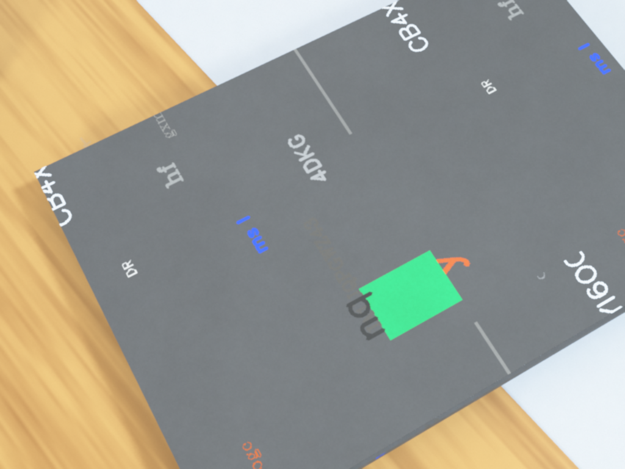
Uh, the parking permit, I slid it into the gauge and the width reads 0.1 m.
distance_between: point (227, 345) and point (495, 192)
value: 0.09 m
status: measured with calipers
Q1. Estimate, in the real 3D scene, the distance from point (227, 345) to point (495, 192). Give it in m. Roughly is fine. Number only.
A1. 0.09

